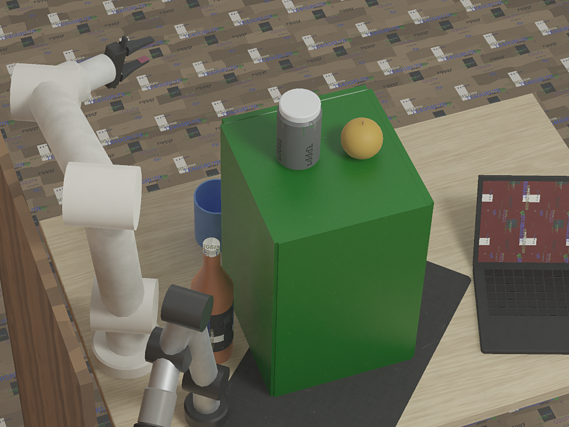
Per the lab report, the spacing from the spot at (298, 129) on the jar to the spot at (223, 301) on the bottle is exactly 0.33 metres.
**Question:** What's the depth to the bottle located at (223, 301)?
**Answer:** 2.59 metres

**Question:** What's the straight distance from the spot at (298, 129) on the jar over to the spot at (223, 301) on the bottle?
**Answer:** 0.33 metres

